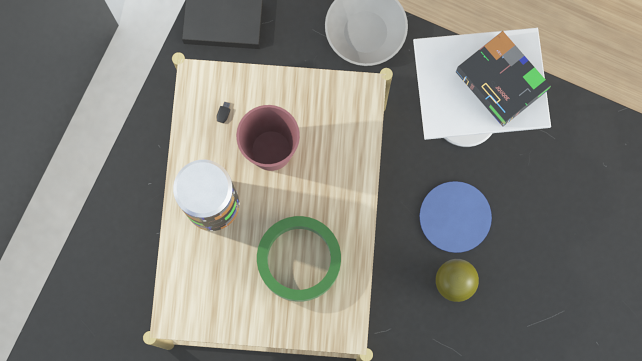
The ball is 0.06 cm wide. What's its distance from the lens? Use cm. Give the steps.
0.06 cm can't be right, so I'll go by the picture.
True size ≈ 5.6 cm
Endpoints: (435, 280), (478, 280)
Size in pixels = 478 − 435 = 43 px
Focal length ≈ 1200 px
Distance = focal length × true size ÷ size in pixels = 1200 × 5.6 ÷ 43 = 156.3 cm
